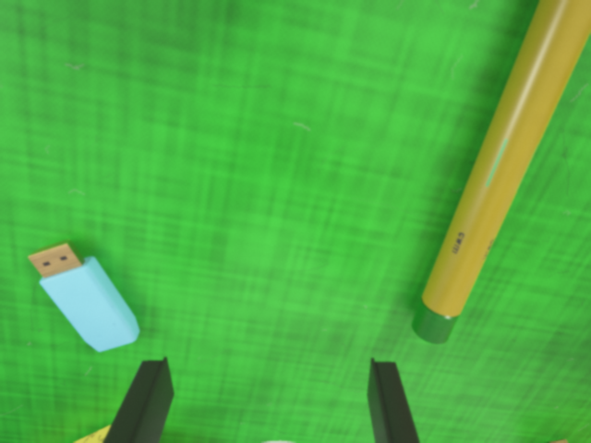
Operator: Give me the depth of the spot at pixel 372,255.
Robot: 14.4 cm.
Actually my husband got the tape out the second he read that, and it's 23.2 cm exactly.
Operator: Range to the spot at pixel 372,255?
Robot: It's 23.2 cm.
